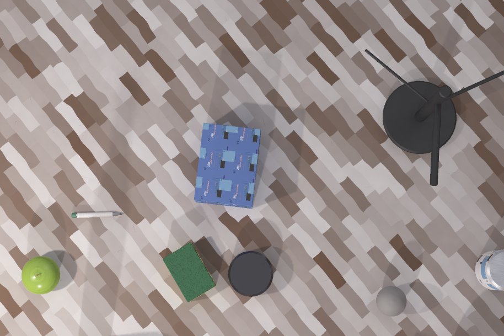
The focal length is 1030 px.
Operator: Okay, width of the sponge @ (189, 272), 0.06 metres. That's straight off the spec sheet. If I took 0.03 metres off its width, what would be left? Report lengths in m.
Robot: 0.03 metres
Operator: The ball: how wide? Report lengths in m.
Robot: 0.05 metres
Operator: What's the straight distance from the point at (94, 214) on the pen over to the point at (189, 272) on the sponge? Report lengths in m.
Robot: 0.21 metres
